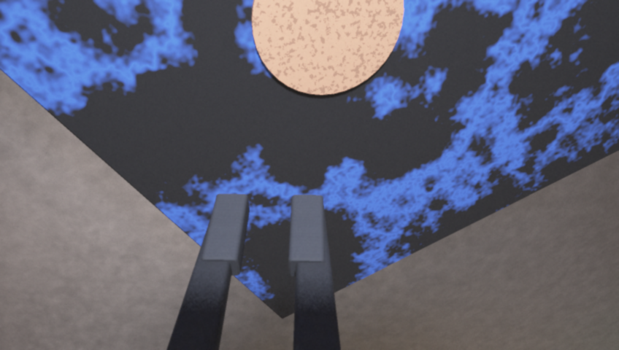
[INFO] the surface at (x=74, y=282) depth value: 130.5 centimeters
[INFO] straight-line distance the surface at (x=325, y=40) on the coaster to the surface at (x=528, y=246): 182 centimeters
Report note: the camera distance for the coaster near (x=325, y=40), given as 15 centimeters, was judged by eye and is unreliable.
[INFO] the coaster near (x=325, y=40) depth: 24.6 centimeters
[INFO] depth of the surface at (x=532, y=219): 163.4 centimeters
